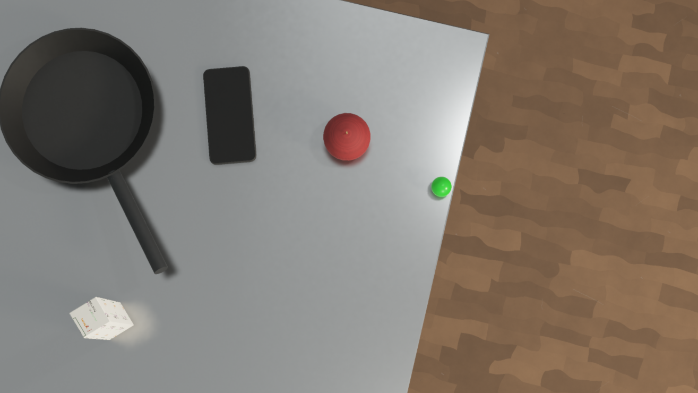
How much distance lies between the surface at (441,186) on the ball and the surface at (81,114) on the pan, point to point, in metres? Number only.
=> 0.57
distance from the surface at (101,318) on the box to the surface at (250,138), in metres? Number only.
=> 0.39
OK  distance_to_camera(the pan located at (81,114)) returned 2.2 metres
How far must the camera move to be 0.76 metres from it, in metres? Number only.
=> 1.44
